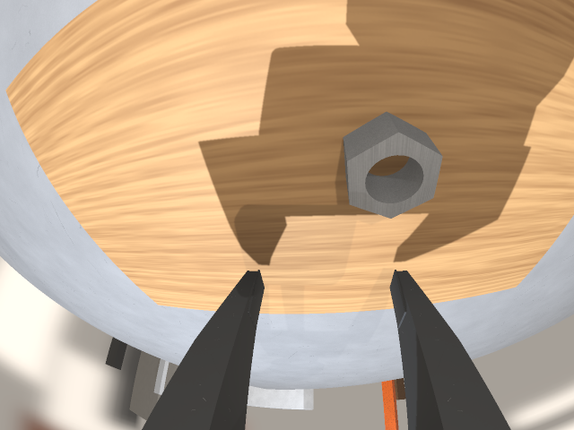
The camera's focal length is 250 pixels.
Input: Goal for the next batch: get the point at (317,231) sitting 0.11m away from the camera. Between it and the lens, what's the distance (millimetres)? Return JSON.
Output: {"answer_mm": 125}
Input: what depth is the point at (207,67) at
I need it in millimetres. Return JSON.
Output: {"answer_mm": 73}
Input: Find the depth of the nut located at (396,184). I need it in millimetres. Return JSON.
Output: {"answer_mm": 91}
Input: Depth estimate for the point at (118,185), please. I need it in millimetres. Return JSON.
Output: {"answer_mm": 115}
